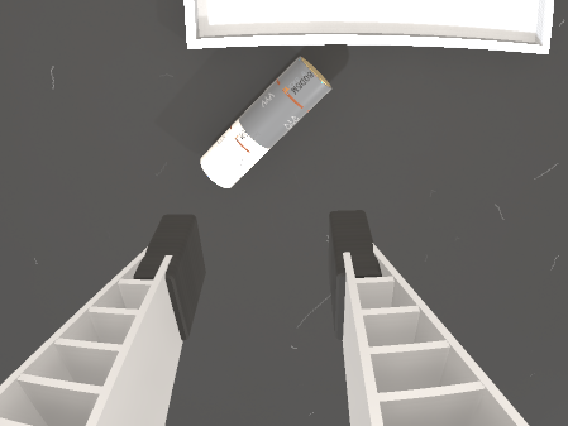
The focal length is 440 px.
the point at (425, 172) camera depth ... 229 mm.
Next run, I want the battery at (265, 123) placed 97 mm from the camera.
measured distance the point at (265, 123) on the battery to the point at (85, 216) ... 127 mm.
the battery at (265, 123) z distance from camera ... 193 mm.
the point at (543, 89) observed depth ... 204 mm.
